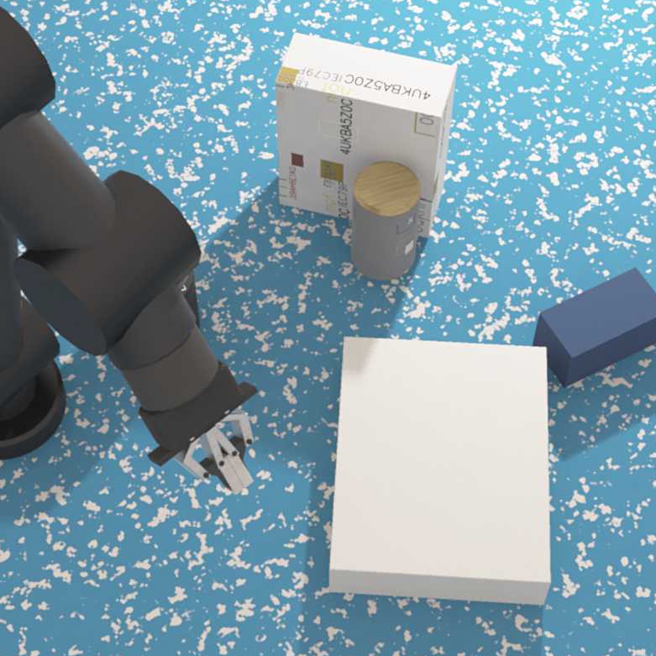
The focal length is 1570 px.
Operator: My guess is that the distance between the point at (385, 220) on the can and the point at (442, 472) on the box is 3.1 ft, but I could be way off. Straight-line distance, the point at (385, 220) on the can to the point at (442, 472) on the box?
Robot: approx. 0.8 ft
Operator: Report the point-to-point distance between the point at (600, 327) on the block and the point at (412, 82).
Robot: approx. 1 ft
